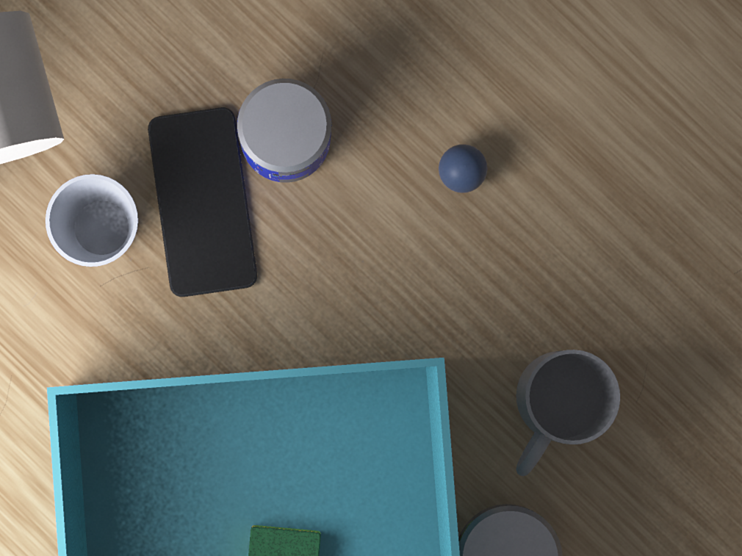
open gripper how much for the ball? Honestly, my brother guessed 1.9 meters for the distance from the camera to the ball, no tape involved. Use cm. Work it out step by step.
Distance ≈ 199.0 cm
Edges: (438, 168), (486, 168)
Apparent size = 486 − 438 = 48 px
Focal length ≈ 2450 px
Actual size = distance × apparent size / focal length = 199.0 × 48 / 2450 = 3.9 cm
